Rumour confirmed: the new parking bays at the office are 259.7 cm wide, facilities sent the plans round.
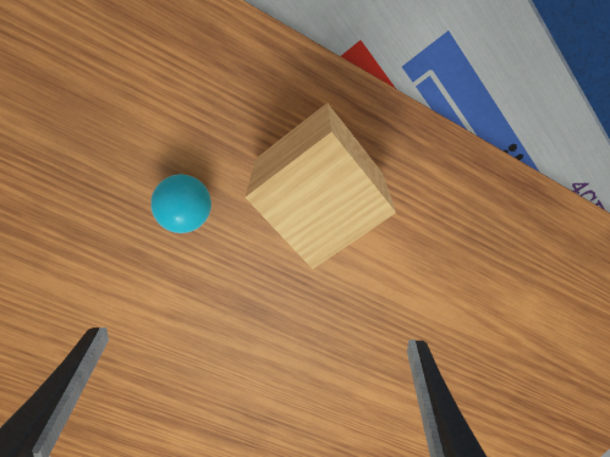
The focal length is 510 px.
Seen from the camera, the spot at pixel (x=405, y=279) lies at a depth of 27.8 cm.
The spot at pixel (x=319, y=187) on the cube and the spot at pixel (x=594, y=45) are 112.9 cm apart.
